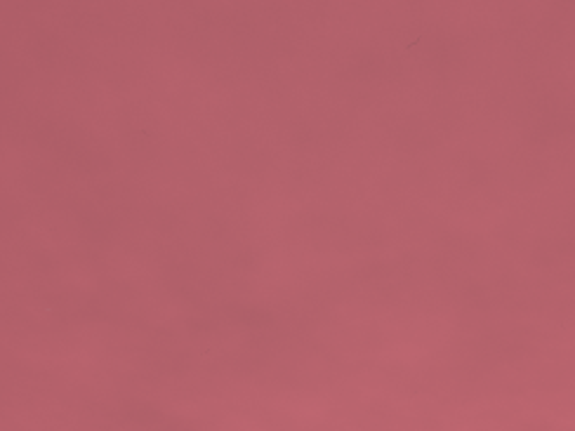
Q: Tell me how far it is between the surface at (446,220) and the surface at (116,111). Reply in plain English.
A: Somewhere around 4.3 inches.
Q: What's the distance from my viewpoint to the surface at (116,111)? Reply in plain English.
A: I'd say 8.8 inches.
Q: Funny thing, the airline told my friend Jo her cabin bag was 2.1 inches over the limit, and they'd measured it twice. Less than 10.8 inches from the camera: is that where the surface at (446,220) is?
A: Yes
